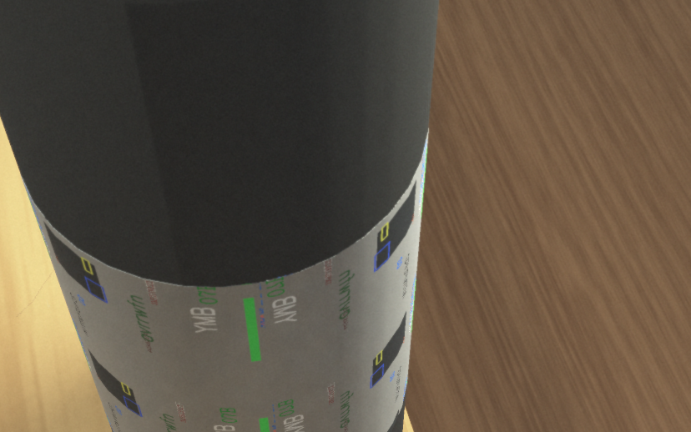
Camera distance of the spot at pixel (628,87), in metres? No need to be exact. 1.54m
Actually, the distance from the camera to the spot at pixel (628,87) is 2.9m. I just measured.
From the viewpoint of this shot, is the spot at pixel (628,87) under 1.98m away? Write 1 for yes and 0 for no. 0
